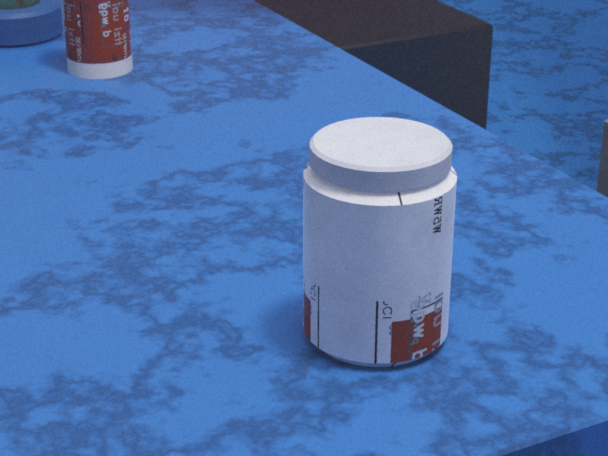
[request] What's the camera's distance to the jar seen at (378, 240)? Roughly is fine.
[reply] 67 centimetres
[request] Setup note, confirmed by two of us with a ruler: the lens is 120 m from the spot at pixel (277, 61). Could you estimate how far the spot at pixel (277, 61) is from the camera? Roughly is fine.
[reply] Roughly 122 centimetres. The 120 m figure must have the wrong number or unit.
